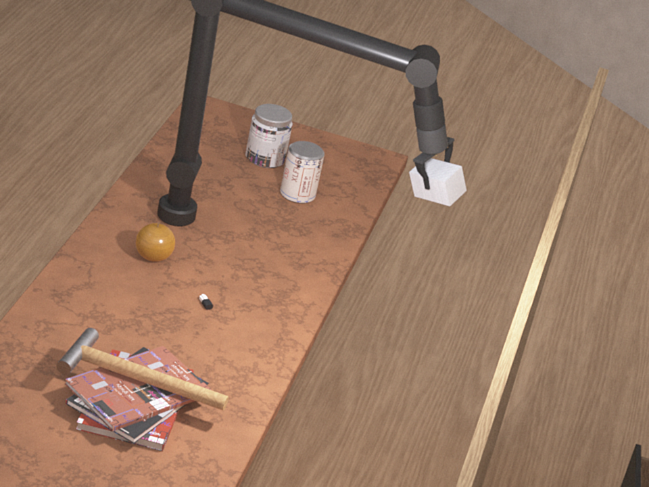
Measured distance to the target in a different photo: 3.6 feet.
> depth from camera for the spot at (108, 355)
9.5 feet
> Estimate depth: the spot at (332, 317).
14.5 feet
